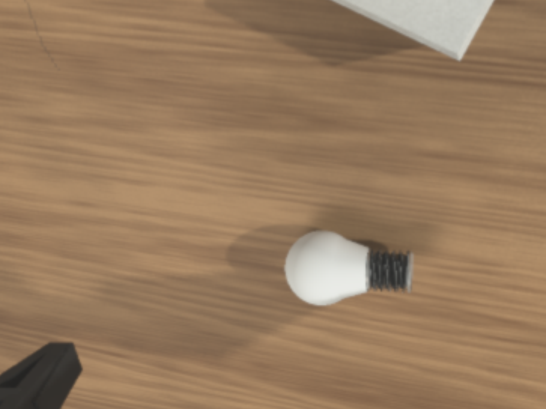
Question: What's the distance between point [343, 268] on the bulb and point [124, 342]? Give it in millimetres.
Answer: 106 mm

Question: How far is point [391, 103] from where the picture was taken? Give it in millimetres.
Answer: 124 mm

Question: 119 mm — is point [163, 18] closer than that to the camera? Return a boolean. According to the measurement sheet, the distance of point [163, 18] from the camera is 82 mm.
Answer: true

